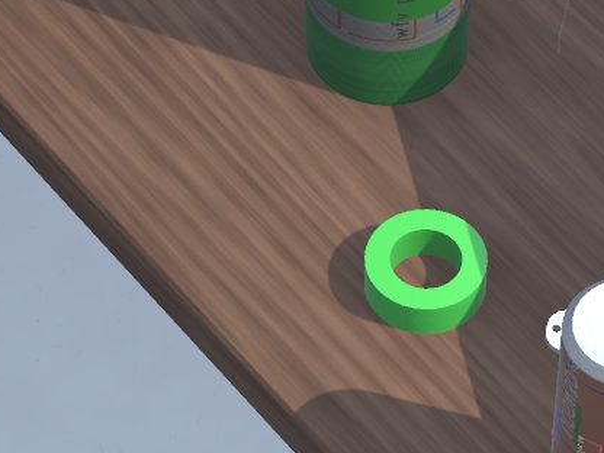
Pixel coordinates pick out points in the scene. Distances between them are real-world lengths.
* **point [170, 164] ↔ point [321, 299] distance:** 0.1 metres
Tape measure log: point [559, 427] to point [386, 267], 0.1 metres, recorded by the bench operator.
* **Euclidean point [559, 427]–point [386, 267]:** 0.1 metres
